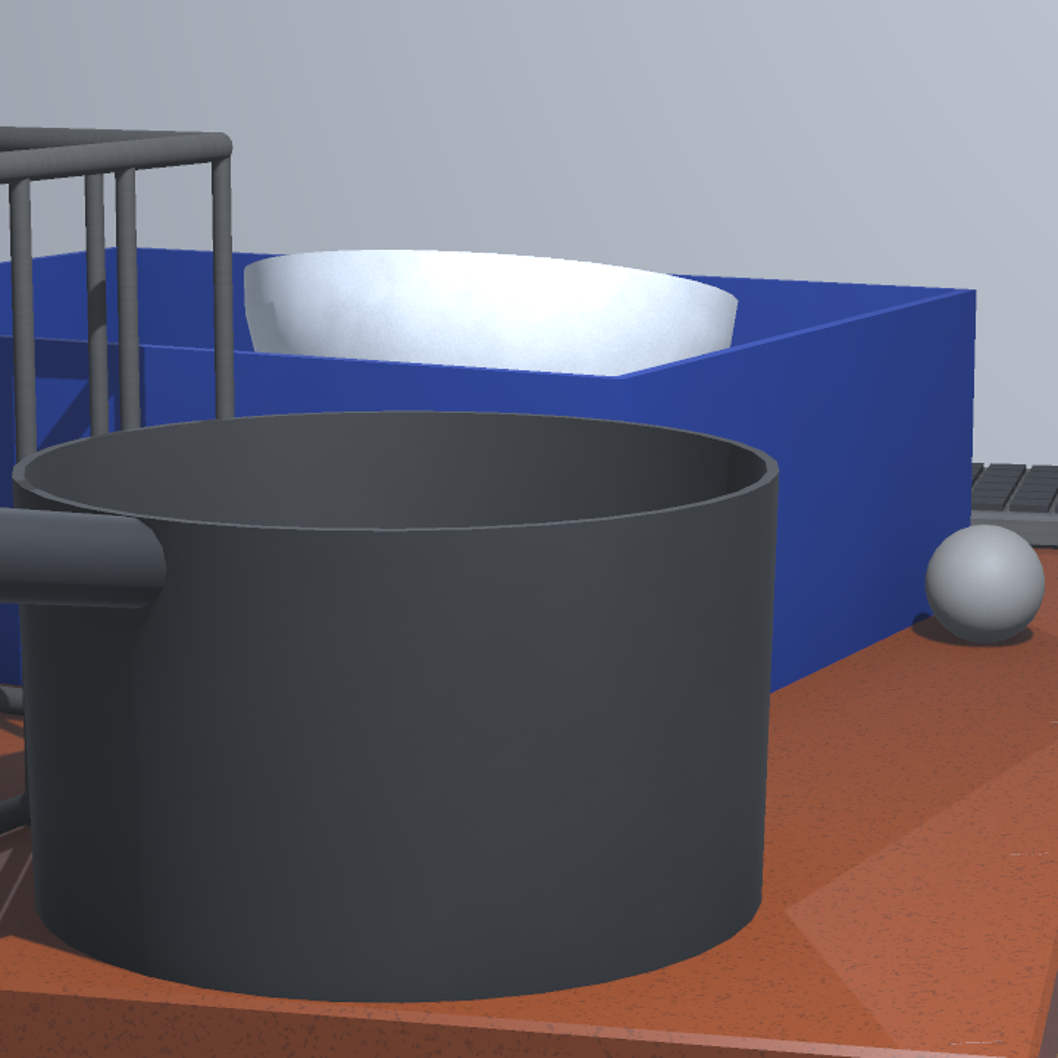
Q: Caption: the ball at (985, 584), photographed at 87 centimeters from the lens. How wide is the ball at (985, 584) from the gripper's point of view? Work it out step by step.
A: Distance from the camera ≈ 87.0 cm, as given
Opposite edges: (926, 584), (1044, 584)
Apparent size = 1044 − 926 = 118 px
Focal length ≈ 3230 px
True size = distance from the camera × apparent size ÷ focal length = 87.0 × 118 ÷ 3230 = 3.2 cm
